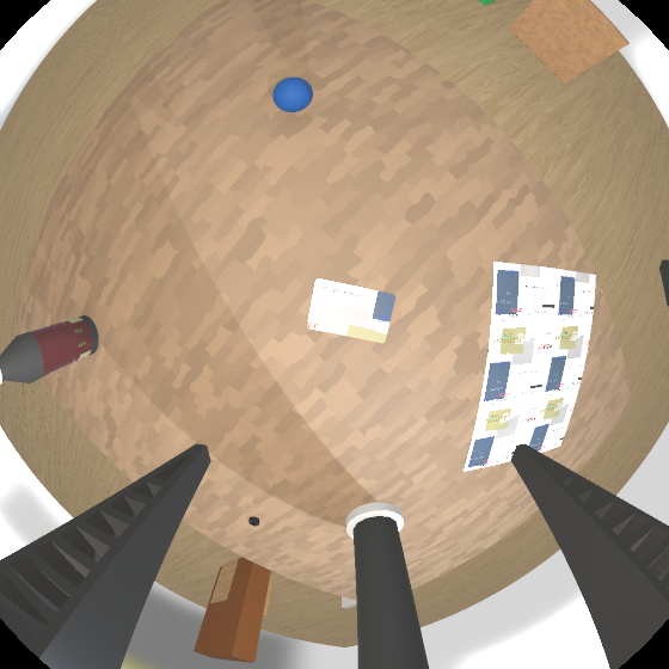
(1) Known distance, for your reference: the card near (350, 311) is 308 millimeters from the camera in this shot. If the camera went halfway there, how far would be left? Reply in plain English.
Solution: Going by the figure you gave, it's 154 millimeters.
